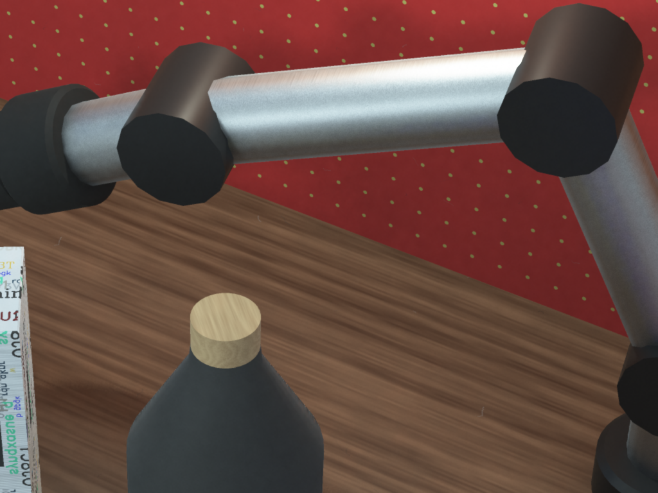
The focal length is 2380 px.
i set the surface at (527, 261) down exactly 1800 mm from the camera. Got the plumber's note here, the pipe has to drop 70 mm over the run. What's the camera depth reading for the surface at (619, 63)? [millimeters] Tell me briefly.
1454 mm from the camera.
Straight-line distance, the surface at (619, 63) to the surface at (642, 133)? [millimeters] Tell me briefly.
I get 225 mm.
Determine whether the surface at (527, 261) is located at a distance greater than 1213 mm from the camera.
Yes.
